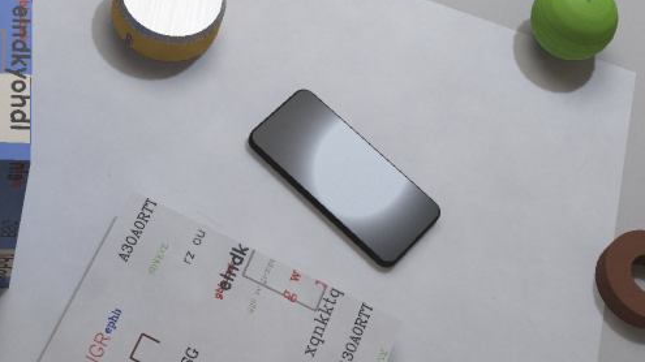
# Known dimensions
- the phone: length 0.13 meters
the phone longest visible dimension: 0.13 meters.
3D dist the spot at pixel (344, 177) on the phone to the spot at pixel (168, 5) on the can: 0.169 meters.
